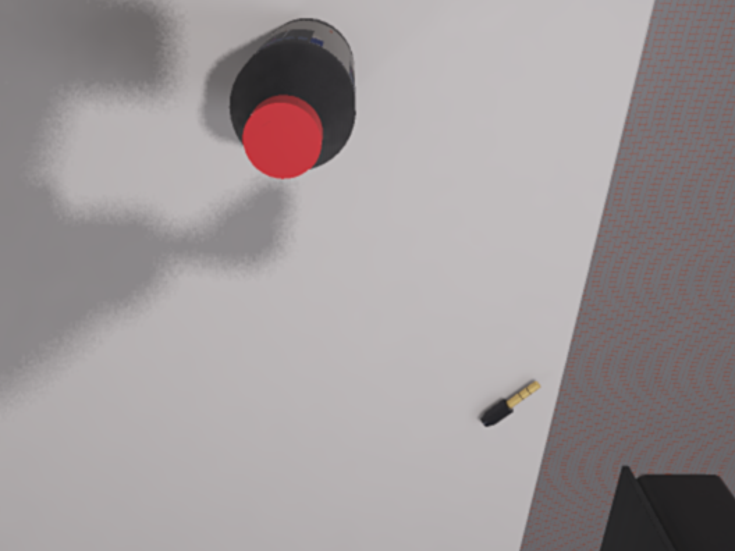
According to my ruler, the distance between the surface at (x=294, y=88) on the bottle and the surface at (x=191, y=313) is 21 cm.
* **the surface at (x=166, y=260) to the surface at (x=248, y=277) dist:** 5 cm
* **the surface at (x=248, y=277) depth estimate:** 36 cm
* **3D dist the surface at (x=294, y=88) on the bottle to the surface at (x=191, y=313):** 21 cm
